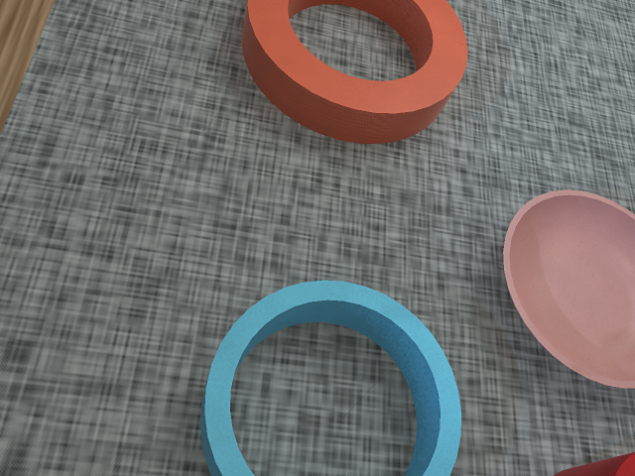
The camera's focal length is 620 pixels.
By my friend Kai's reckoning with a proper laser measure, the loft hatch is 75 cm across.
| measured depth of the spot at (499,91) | 34.4 cm |
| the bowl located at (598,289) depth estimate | 29 cm |
